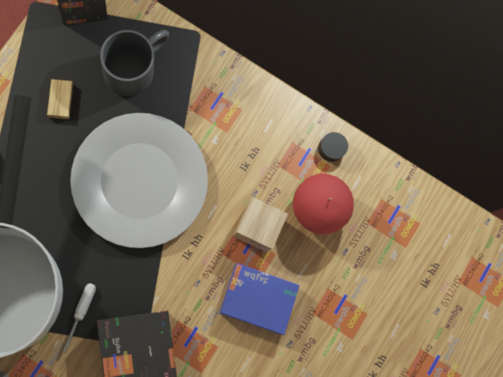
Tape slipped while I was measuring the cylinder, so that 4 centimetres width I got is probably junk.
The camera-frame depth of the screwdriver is 114.5 centimetres.
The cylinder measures 4.4 centimetres across.
